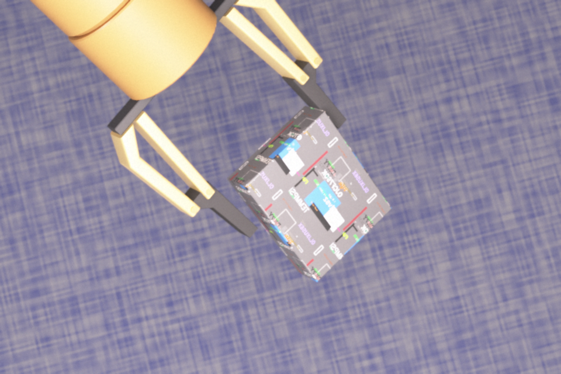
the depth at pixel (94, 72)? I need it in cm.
110.1 cm
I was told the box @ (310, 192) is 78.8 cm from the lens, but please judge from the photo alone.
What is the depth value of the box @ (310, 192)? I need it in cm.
76.5 cm
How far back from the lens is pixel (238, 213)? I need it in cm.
74.9 cm
